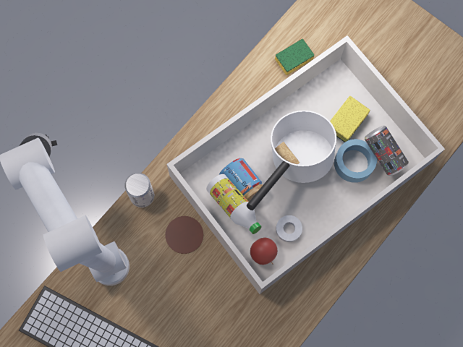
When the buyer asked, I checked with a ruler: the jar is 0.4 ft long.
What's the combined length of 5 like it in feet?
2 ft
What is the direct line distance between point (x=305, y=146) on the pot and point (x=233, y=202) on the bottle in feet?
1.2 ft
